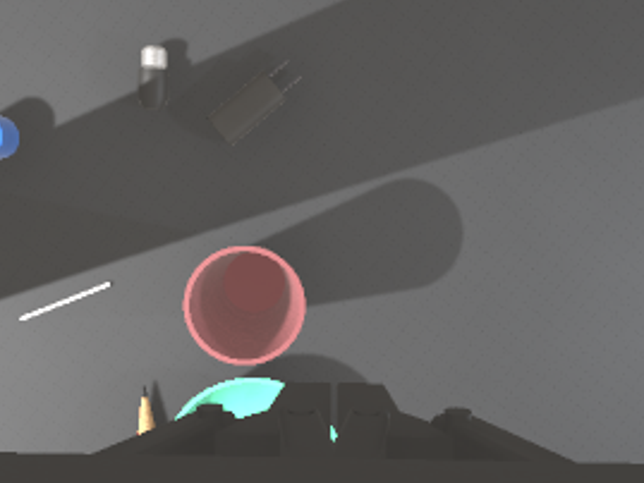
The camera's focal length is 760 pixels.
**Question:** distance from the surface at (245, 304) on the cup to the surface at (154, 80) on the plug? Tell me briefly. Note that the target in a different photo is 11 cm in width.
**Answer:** Close to 15.4 cm.

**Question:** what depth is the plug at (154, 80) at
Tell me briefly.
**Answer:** 47.4 cm or so.

